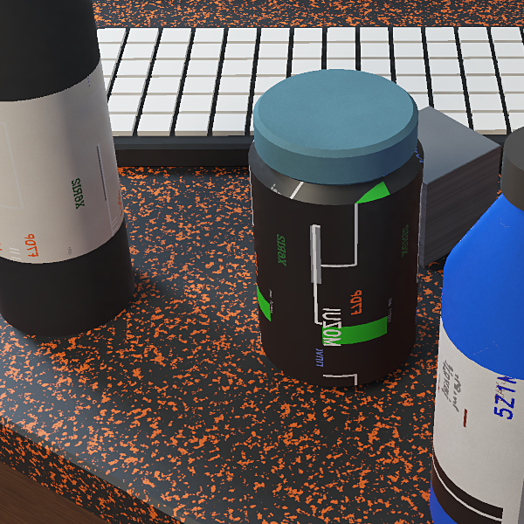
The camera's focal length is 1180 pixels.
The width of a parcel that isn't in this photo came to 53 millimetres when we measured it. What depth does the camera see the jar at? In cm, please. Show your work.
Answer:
True size ≈ 6.3 cm
Opposite edges: (253, 227), (420, 227)
Size in the image = 420 − 253 = 167 px
Distance from the camera = focal length × true size / size in the image = 1180 × 6.3 / 167 = 44.5 cm
